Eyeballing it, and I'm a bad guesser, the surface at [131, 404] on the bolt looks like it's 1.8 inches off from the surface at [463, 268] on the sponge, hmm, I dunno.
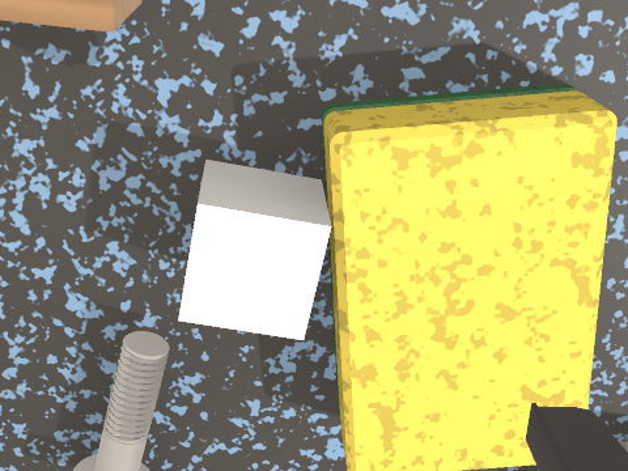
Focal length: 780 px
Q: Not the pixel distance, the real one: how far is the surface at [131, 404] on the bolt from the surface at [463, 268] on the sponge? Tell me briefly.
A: Roughly 3.5 inches in a straight line.
